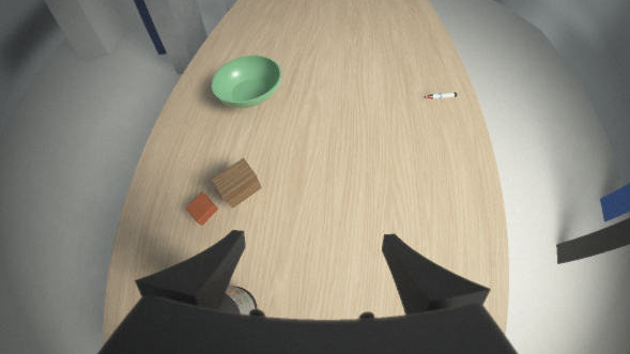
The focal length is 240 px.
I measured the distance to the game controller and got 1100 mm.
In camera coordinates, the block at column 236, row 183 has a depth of 264 mm.
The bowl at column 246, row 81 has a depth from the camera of 385 mm.
